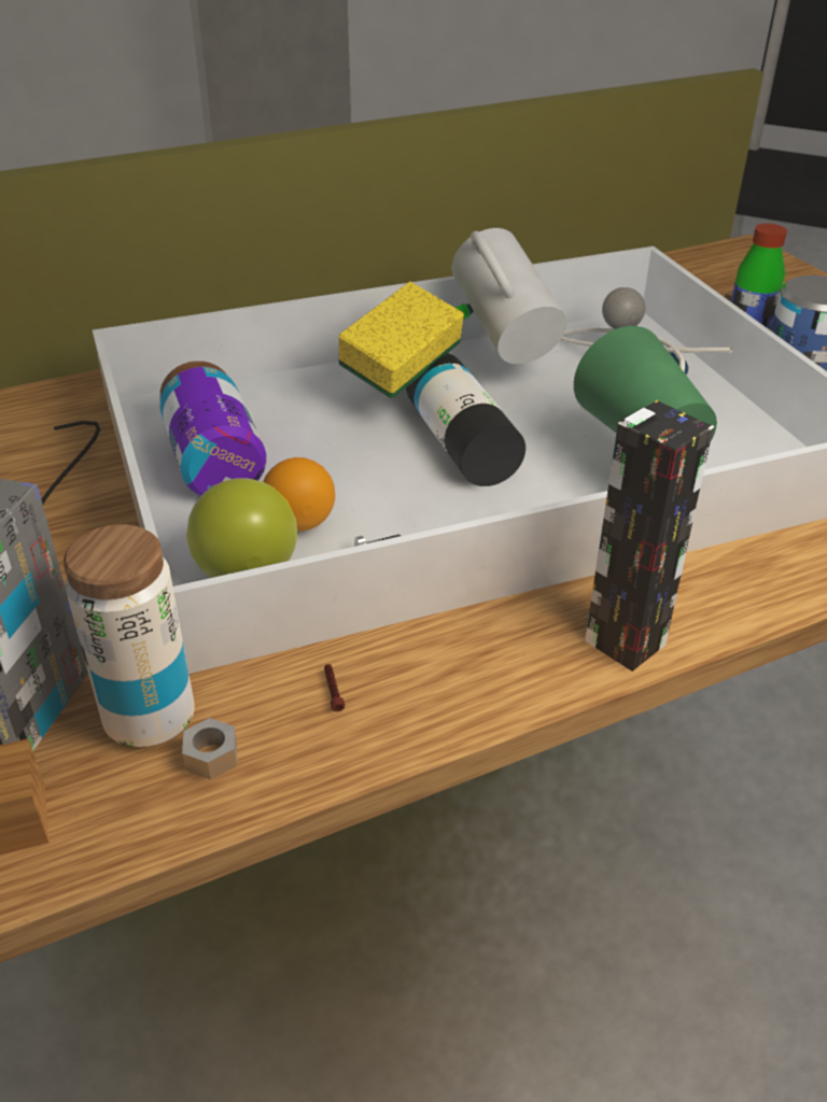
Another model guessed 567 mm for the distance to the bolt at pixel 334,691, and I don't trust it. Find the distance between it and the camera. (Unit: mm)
Estimated at 697 mm.

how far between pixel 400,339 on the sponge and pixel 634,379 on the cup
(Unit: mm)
I get 219 mm.

